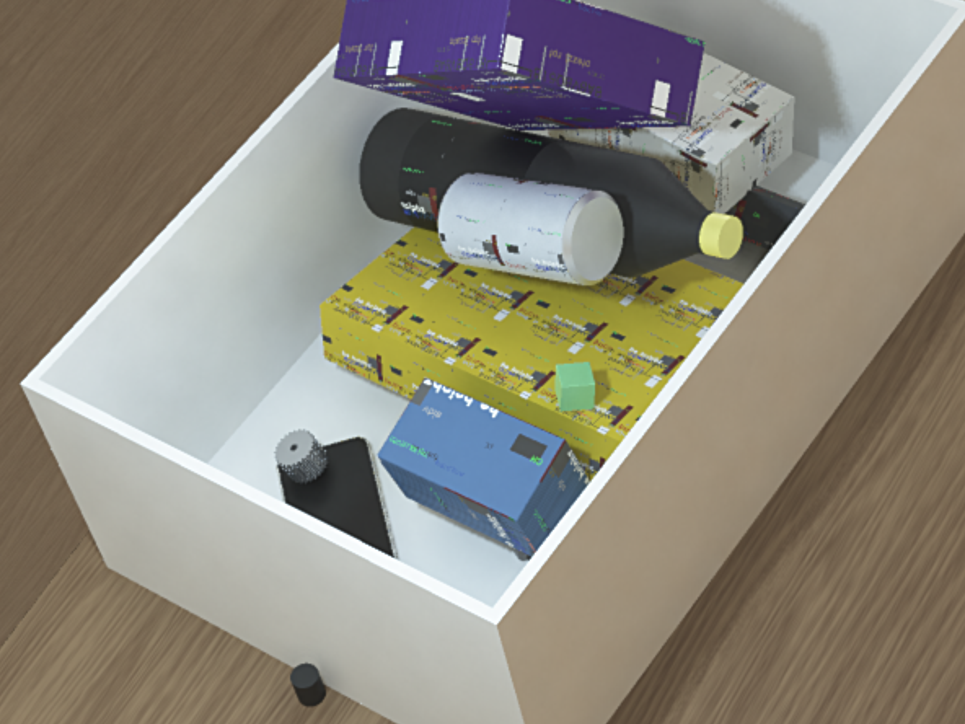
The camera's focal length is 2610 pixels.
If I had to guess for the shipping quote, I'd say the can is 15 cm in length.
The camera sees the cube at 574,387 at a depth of 183 cm.
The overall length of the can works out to 13 cm.
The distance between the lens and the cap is 182 cm.
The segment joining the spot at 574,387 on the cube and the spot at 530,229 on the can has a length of 12 cm.
